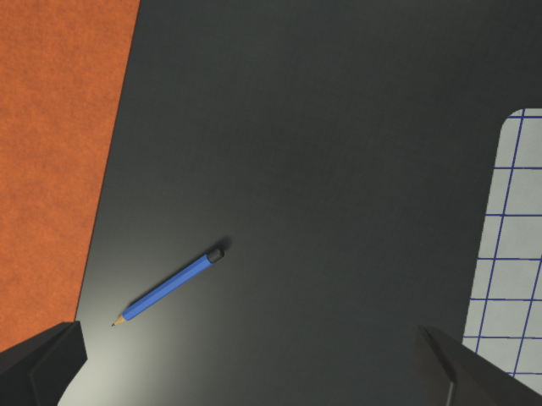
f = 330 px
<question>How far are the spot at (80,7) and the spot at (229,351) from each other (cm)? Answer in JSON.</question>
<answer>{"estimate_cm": 112}</answer>
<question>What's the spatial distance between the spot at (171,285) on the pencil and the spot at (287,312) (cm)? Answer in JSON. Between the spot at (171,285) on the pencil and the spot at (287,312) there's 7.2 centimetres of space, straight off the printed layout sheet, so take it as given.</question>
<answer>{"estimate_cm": 7.2}</answer>
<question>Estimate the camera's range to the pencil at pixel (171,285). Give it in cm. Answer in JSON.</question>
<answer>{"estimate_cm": 19.6}</answer>
